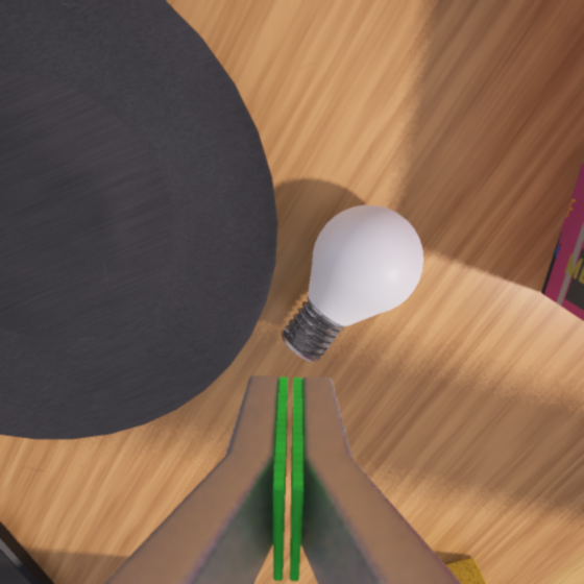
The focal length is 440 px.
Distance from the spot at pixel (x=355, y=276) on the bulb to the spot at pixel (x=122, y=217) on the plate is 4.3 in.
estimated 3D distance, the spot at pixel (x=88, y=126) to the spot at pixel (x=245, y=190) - 2.8 in
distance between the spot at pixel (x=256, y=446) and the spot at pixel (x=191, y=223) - 5 in
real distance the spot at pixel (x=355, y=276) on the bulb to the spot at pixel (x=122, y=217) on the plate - 4.3 in
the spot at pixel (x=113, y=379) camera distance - 8.7 in
